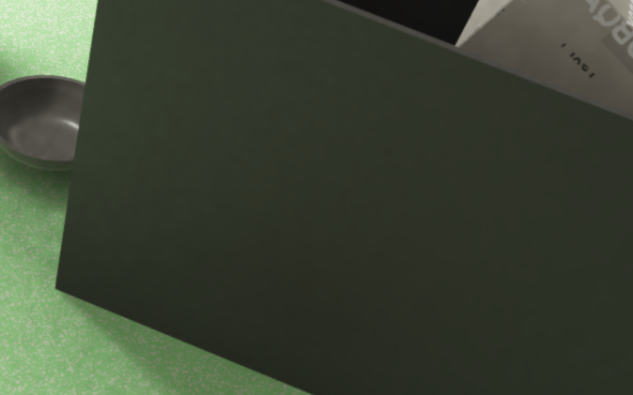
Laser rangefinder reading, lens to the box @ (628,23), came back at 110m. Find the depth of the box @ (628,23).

I think there's been a mix-up: it looks like 0.552m, not 110m.

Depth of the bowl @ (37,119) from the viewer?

About 0.743m

